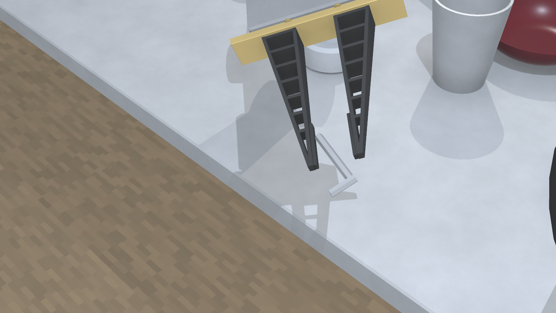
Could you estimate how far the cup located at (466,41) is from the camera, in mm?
740 mm
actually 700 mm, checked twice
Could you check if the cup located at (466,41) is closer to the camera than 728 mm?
yes
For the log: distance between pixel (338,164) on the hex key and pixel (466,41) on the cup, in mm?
374 mm
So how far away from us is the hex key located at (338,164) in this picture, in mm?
380 mm
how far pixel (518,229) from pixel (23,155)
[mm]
1335 mm
